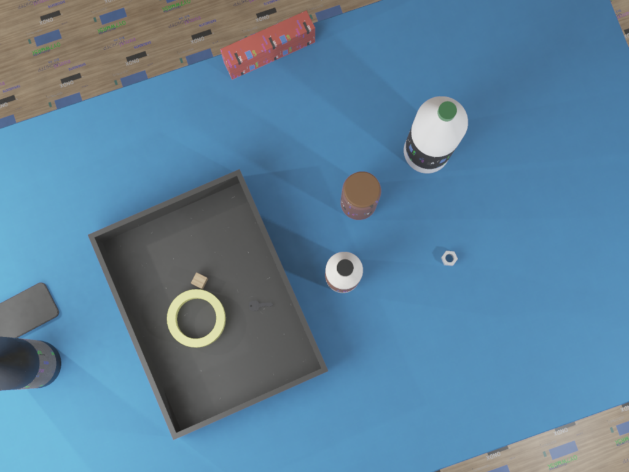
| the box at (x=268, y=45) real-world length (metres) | 0.18 |
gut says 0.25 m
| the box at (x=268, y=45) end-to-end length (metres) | 0.18 |
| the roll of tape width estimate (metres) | 0.11 |
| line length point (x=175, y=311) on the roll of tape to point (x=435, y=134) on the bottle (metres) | 0.58 |
